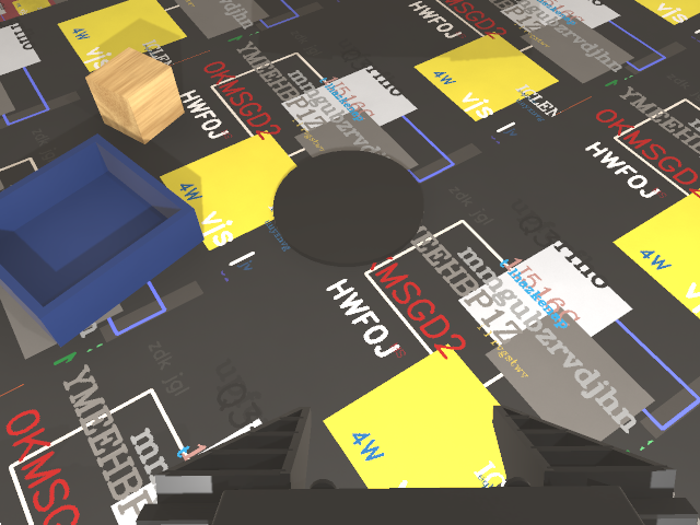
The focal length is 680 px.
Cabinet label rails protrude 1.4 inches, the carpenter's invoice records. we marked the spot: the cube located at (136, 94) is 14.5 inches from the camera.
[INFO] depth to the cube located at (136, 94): 14.5 inches
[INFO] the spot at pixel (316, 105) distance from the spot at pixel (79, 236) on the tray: 6.1 inches
